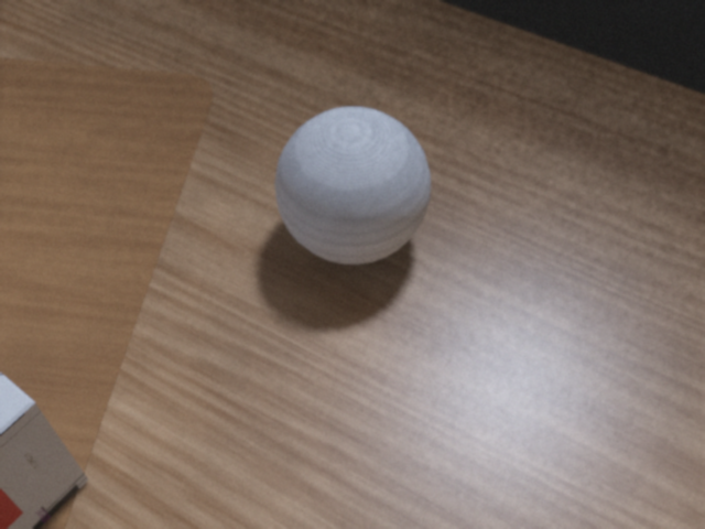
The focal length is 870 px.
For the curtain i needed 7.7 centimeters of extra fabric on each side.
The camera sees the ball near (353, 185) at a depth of 29 centimeters.
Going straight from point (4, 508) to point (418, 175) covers 17 centimeters.
